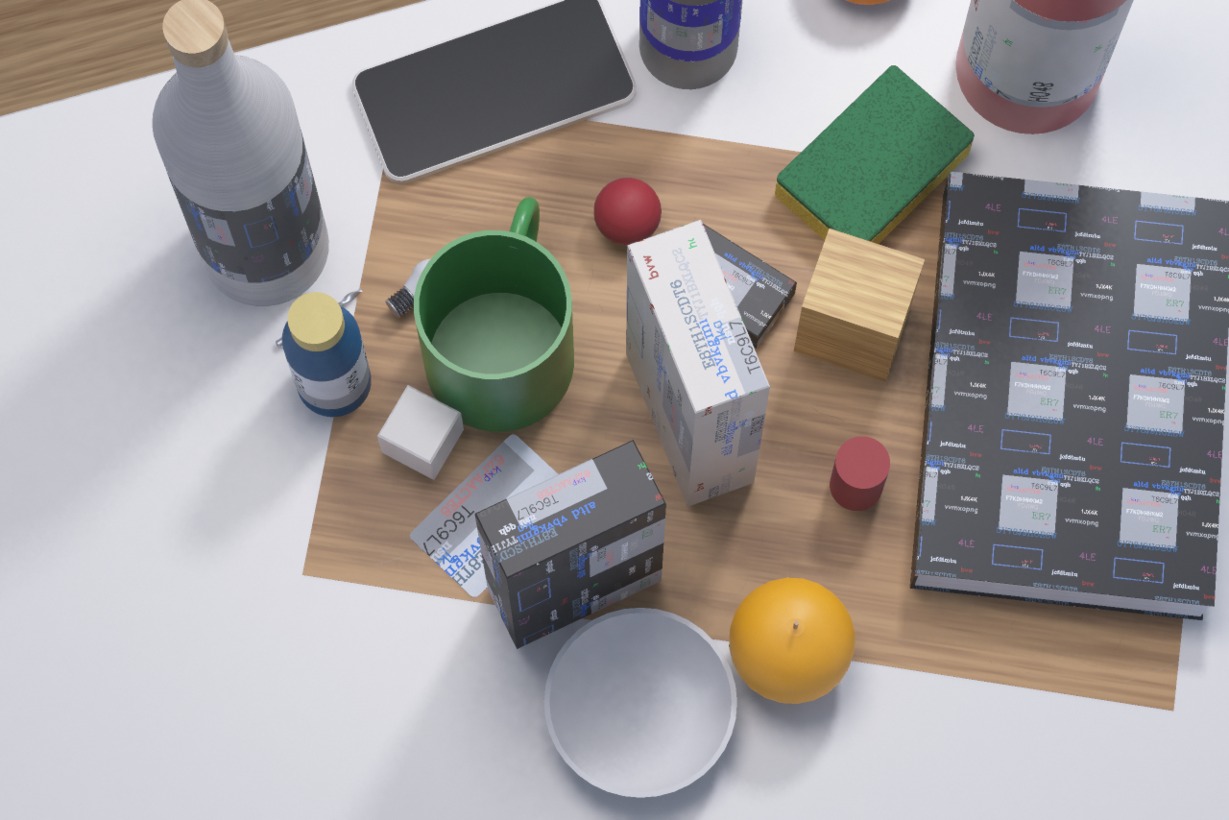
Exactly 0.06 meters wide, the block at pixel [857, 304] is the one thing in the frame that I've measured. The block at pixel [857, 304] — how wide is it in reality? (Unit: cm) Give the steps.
Real size ≈ 6.0 cm (as stated)
No estimate is needed, so the answer is 6.0 cm.
